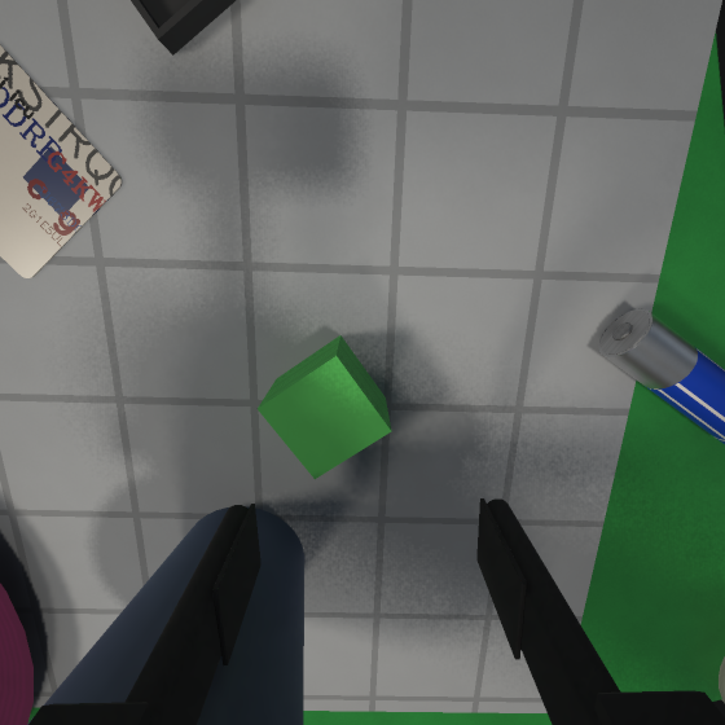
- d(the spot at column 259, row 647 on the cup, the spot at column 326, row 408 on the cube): 2.8 inches.
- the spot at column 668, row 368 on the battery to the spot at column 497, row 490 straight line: 3.2 inches.
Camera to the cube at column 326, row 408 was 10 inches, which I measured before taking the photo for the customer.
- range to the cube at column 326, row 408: 10 inches.
